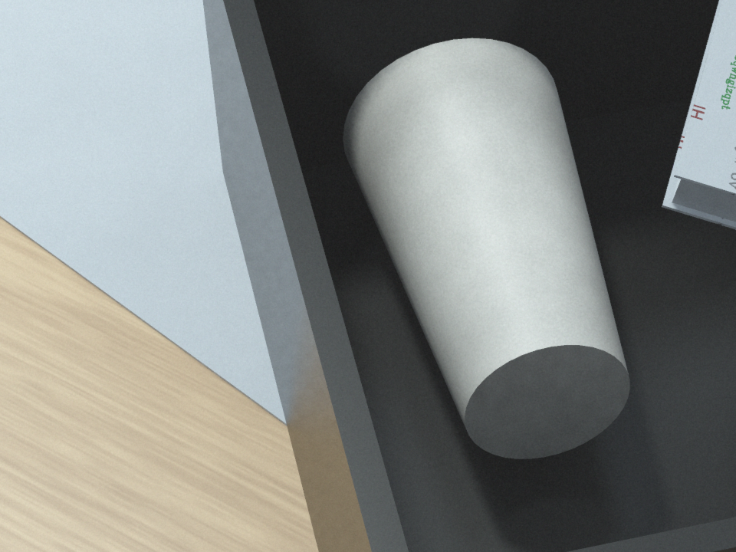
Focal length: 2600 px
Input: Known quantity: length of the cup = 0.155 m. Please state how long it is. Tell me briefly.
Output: No need to estimate: it's 0.155 m.
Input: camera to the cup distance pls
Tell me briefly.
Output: It's 0.876 m away.
